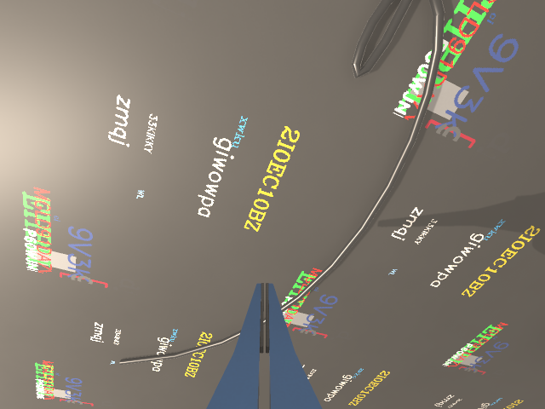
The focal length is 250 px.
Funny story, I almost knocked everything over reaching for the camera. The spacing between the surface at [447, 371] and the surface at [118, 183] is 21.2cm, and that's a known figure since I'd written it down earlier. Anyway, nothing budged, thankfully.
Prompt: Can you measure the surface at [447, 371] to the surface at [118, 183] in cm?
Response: 21.2cm

